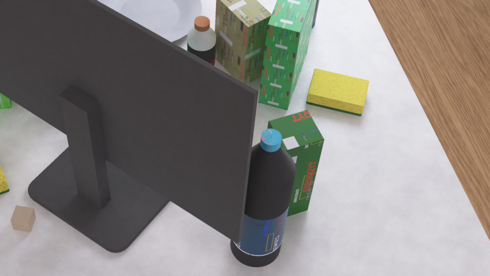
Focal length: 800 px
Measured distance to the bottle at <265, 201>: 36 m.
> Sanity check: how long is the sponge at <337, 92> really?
About 0.111 m, I think.
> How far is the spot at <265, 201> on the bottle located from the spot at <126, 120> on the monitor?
About 0.239 m apart.
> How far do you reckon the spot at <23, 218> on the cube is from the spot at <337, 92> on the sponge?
approx 0.638 m
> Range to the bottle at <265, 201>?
36 m can't be right. It looks like about 1.19 m.
